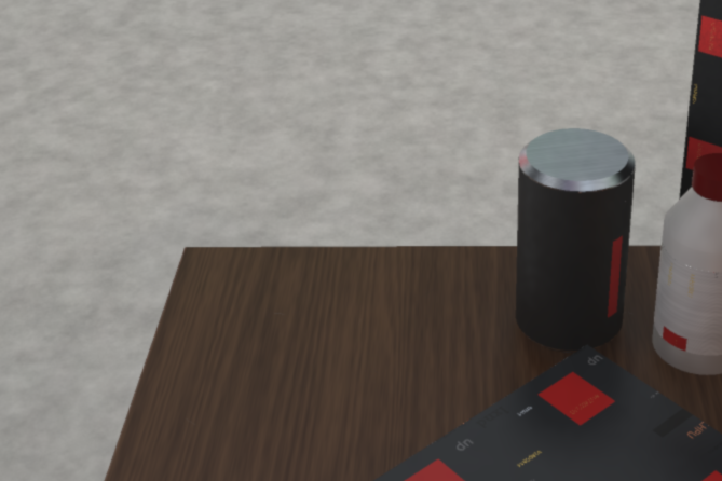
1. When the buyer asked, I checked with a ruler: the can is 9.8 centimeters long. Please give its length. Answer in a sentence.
It's 9.8 centimeters long.
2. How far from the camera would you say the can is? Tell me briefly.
48.9 centimeters.
